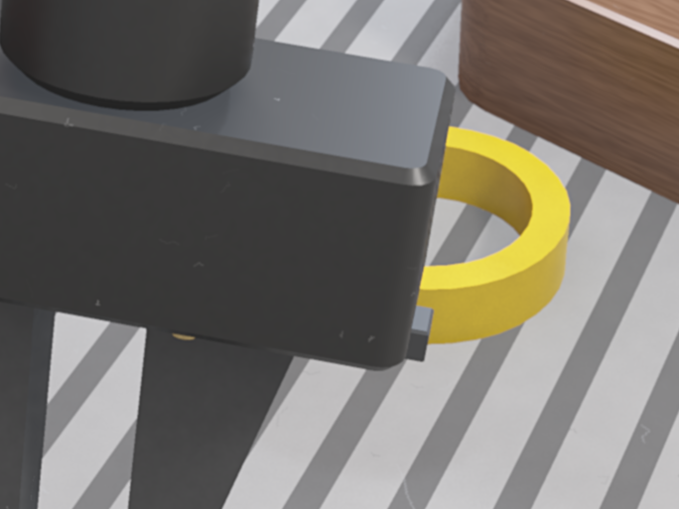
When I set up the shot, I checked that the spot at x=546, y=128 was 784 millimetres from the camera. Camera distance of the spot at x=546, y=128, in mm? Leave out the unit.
784
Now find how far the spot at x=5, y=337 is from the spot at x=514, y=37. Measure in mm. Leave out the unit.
460
